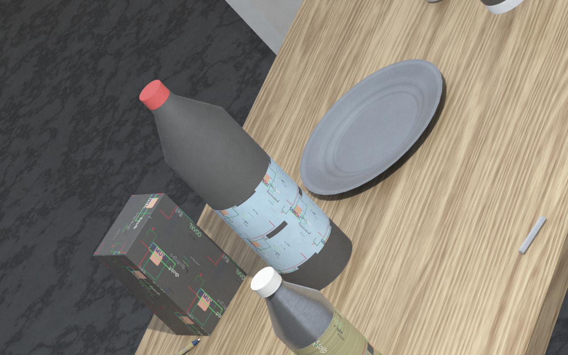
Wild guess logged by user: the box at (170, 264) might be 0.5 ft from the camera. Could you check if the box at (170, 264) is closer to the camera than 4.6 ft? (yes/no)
no

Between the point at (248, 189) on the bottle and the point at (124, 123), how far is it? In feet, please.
9.4 ft

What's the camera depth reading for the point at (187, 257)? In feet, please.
8.7 ft

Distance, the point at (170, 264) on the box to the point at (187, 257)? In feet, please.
0.1 ft

